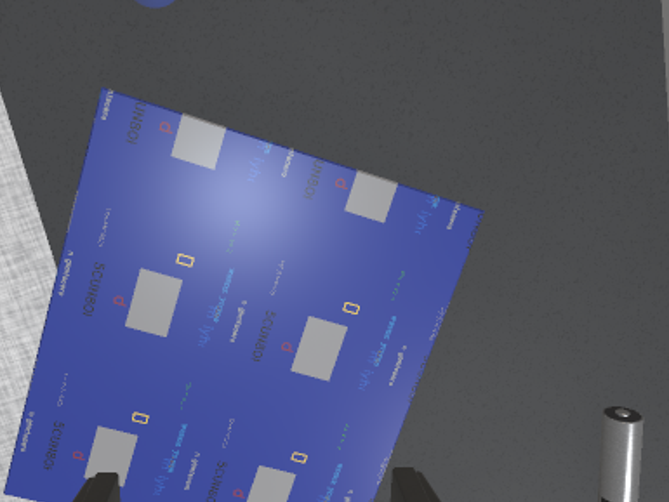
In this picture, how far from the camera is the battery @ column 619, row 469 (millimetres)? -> It's 292 mm away.
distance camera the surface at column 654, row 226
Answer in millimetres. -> Looks like 288 mm.
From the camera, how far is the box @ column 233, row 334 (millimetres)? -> Around 205 mm.
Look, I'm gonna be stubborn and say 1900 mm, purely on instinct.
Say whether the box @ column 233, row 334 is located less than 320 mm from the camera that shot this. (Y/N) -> Y
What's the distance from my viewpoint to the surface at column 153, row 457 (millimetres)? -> Approximately 209 mm.
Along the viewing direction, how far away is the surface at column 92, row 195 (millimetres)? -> Depth: 188 mm.
